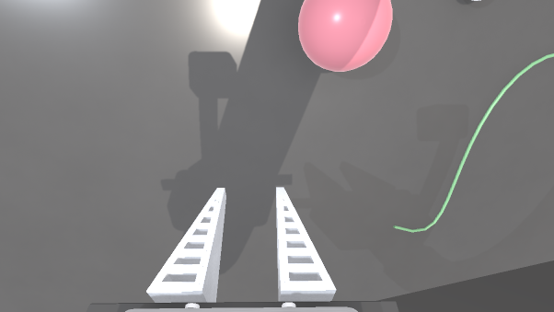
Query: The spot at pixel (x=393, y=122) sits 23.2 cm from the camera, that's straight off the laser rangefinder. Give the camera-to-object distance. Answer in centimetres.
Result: 23.2 cm
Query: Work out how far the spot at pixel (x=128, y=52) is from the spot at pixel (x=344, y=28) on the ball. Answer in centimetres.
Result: about 14.1 cm
